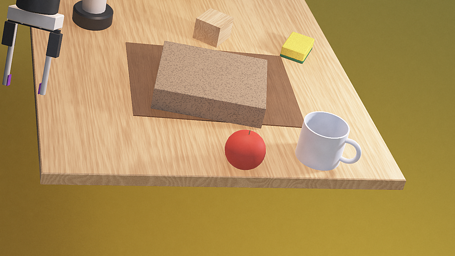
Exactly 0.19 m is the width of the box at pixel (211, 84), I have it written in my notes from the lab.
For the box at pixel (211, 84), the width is 0.19 m.
